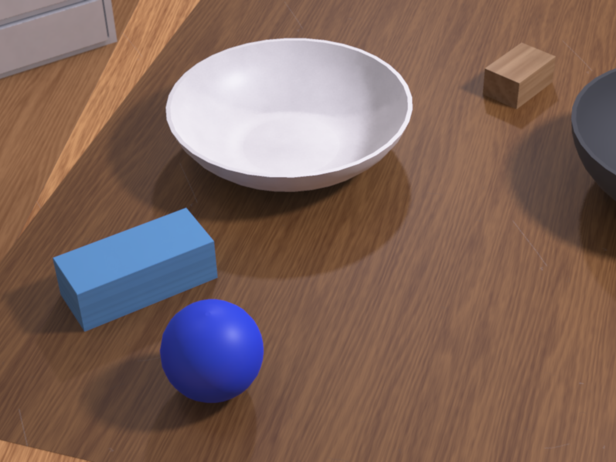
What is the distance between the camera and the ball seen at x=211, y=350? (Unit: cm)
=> 62.2 cm
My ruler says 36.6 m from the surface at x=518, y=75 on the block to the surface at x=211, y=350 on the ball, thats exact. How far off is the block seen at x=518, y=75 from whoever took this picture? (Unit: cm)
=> 86.5 cm
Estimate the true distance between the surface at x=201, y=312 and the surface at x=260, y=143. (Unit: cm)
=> 23.2 cm
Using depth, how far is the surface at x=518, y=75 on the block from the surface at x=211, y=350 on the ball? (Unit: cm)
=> 36.6 m can't be right. It looks like about 36.6 cm.
